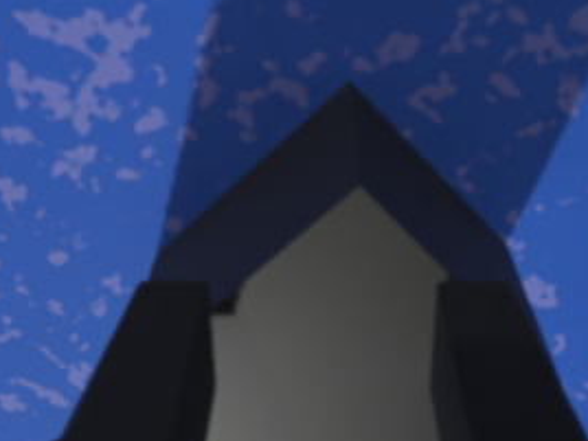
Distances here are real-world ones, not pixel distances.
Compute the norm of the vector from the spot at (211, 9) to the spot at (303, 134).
0.023 meters
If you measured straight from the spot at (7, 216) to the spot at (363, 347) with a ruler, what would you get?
0.072 meters
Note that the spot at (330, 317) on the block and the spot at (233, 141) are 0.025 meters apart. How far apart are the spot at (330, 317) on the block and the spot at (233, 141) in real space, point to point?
0.025 meters
